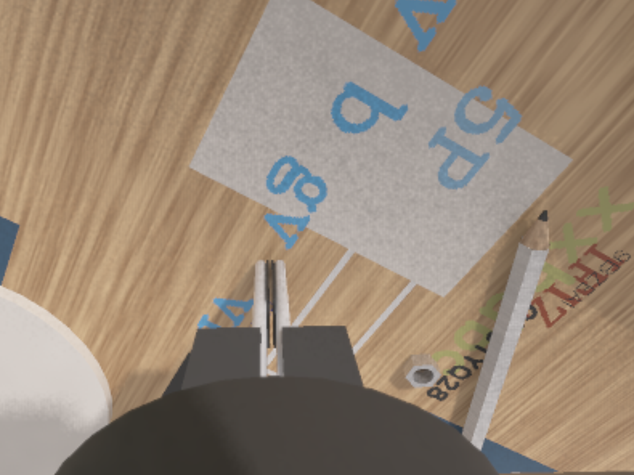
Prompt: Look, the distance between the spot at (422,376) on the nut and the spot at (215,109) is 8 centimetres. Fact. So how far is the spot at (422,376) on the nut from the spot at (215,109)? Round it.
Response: I get 8 centimetres.

